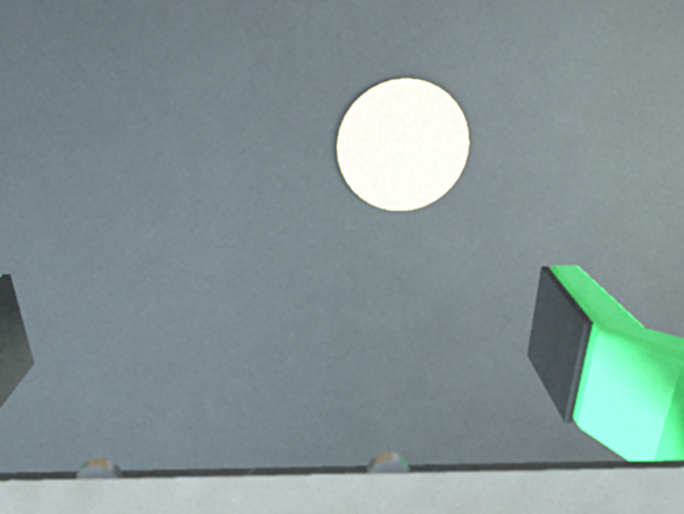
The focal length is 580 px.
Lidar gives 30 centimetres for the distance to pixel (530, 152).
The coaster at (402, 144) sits 29 centimetres from the camera.
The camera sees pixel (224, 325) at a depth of 33 centimetres.
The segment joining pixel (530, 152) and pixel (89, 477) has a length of 29 centimetres.
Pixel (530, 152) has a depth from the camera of 30 centimetres.
